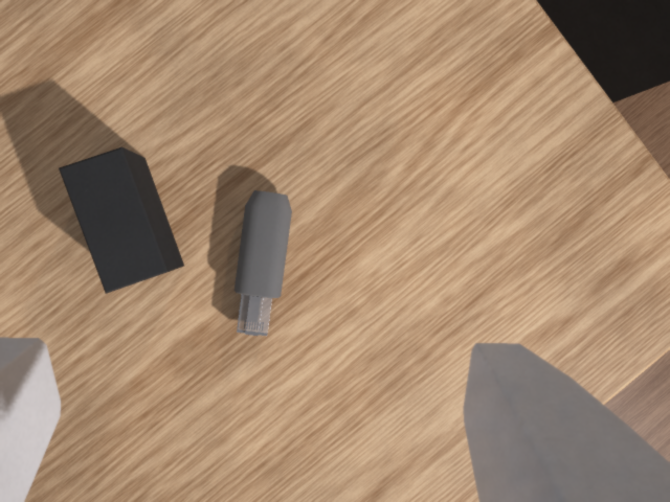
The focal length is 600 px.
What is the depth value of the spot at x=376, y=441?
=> 9.6 inches
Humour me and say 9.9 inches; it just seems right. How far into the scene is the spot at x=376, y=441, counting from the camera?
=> 9.6 inches
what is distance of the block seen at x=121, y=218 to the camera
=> 7.9 inches
